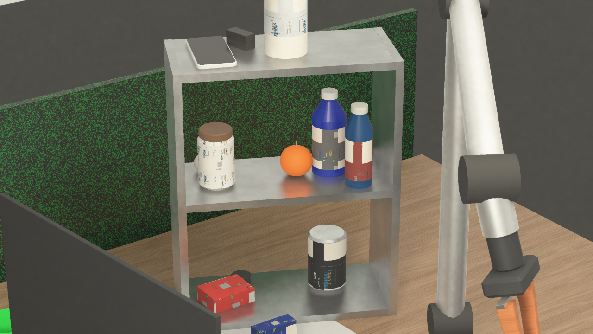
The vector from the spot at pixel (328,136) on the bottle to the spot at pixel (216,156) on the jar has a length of 0.7 feet.
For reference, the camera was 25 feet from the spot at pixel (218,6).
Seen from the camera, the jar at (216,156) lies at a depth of 9.2 feet.
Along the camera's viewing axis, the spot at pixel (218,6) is 25 feet out.
